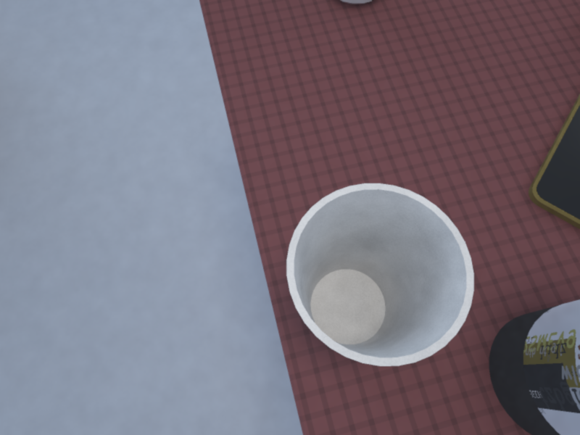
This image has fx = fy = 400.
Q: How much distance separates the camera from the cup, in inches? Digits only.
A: 9.9
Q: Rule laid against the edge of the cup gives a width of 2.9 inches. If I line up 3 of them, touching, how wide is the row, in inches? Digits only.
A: 8.7
